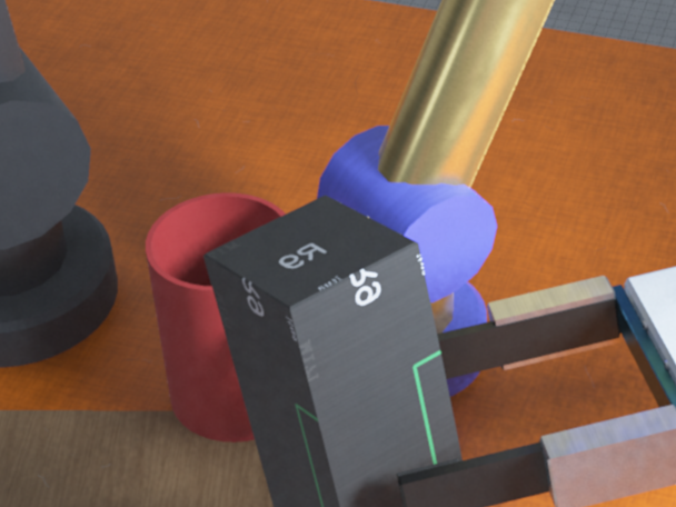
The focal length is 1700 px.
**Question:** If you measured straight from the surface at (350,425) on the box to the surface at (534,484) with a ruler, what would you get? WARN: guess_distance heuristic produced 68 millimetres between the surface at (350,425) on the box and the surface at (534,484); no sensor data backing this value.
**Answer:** 81 millimetres

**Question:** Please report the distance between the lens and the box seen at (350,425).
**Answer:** 695 millimetres

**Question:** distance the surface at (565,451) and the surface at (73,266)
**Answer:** 407 millimetres

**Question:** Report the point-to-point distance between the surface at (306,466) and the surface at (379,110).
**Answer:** 482 millimetres

